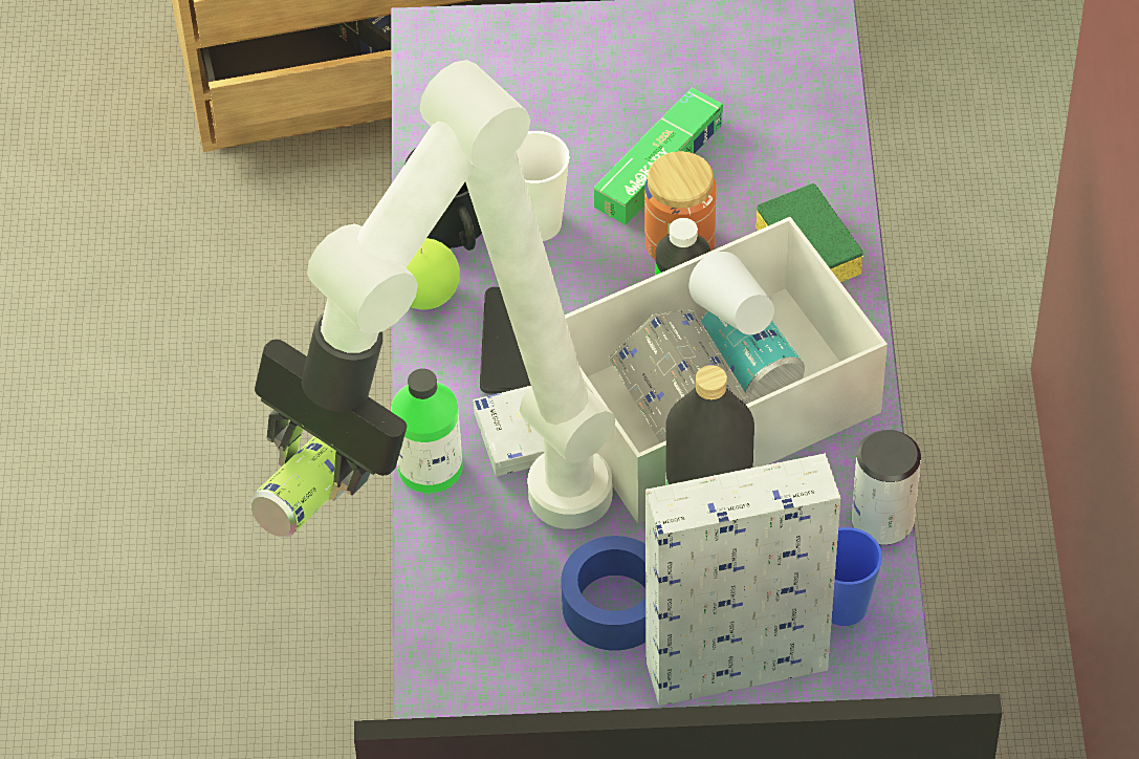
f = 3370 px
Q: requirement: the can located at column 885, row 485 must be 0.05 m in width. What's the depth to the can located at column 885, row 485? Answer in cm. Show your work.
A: Physical size ≈ 6.6 cm
Edges: (854, 484), (917, 489)
Apparent size = √((917 - 854)² + (489 - 484)²) = 63 px
Distance = focal length × physical size / apparent size = 3370 × 6.6 / 63 = 353.0 cm
